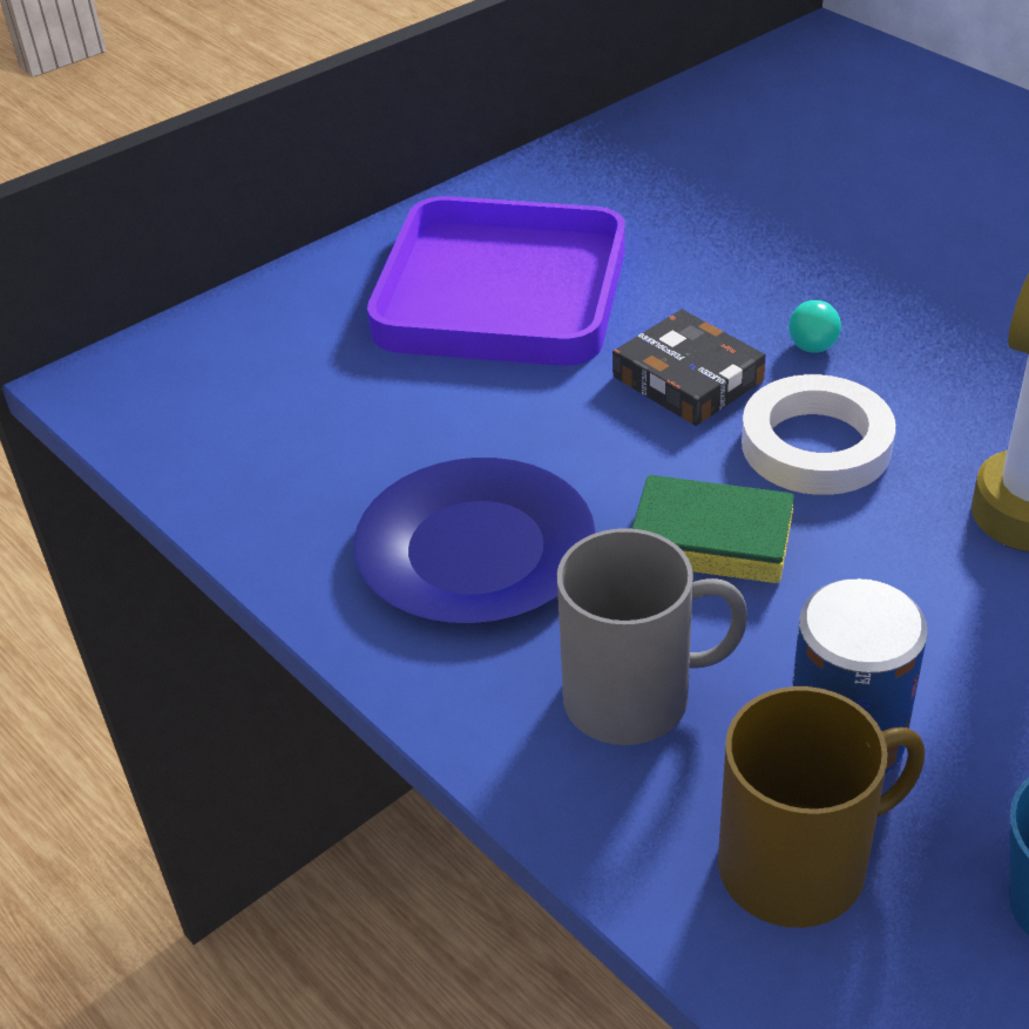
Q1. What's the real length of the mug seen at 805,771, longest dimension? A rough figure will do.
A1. 5 inches.

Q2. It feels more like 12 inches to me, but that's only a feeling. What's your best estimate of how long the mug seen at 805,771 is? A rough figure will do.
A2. 5 inches.

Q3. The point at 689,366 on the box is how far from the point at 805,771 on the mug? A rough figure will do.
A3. 16 inches.

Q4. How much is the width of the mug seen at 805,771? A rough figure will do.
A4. 4 inches.

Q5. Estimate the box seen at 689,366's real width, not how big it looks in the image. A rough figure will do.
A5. 4 inches.

